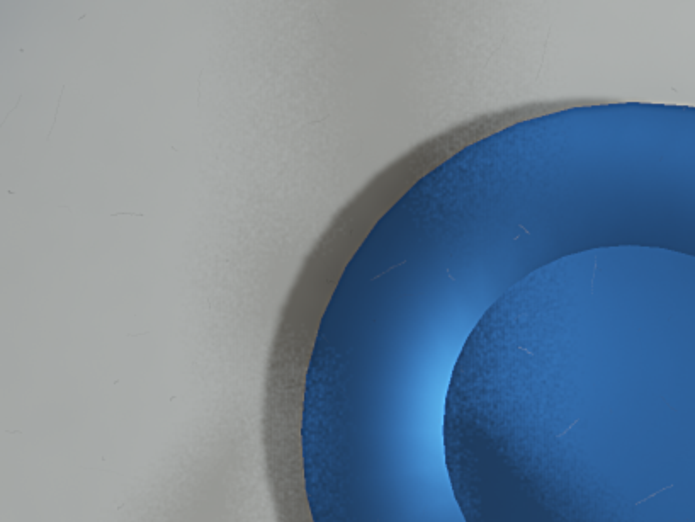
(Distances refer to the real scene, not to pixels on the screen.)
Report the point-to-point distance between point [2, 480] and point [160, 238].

approximately 0.1 m

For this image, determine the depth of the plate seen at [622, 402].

approximately 0.36 m

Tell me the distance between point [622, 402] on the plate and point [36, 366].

approximately 0.2 m

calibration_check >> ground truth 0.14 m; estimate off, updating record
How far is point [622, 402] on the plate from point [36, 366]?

0.14 m

